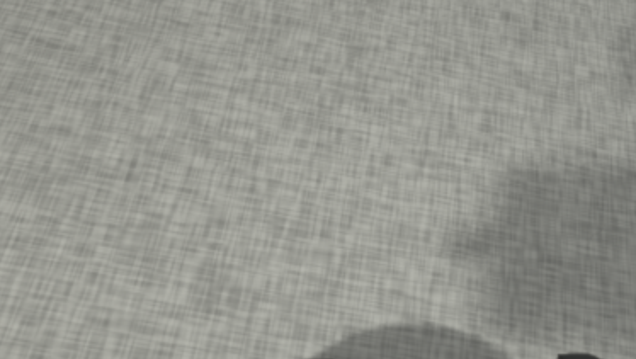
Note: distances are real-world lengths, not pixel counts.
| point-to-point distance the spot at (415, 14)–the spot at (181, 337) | 197 mm |
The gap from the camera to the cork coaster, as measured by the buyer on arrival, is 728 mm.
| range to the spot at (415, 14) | 337 mm |
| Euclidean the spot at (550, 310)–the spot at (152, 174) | 178 mm |
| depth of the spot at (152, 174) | 283 mm |
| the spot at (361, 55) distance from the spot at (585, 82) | 117 mm |
